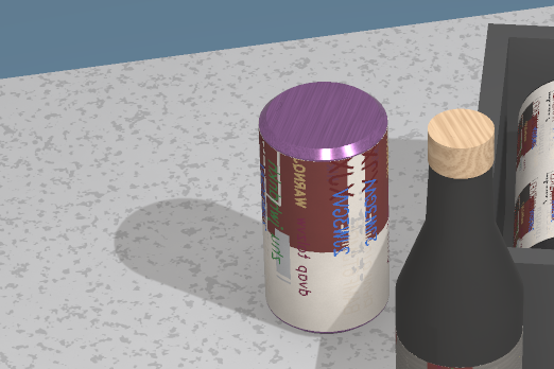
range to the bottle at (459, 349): 1.45 meters
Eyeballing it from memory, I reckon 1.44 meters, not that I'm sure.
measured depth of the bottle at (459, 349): 1.45 meters
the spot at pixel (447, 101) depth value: 1.82 meters
